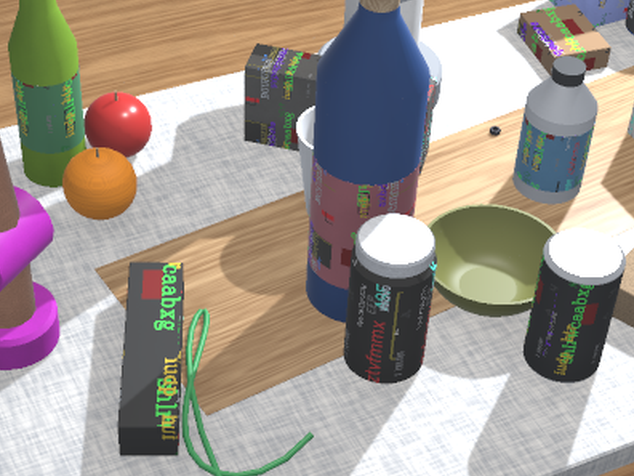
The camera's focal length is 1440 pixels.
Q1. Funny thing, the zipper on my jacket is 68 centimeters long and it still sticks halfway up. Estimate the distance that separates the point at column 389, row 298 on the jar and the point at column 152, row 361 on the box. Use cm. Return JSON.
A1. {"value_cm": 19.8}

